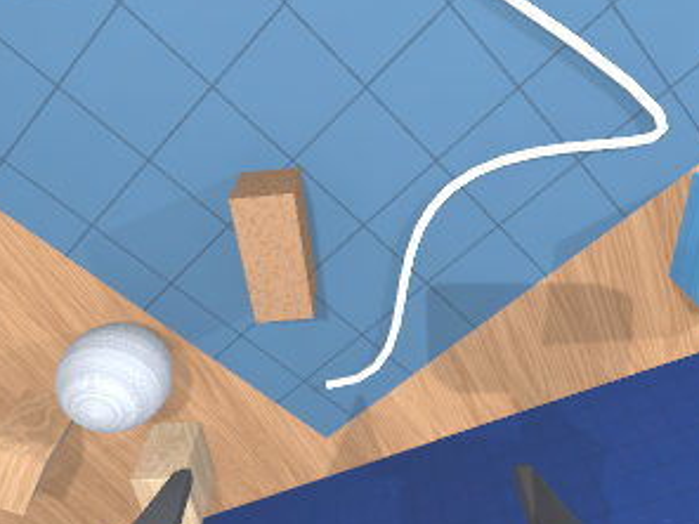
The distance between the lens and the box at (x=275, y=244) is 24 cm.
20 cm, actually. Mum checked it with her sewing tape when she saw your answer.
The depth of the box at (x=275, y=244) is 20 cm.
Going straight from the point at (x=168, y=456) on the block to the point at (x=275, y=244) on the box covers 13 cm.
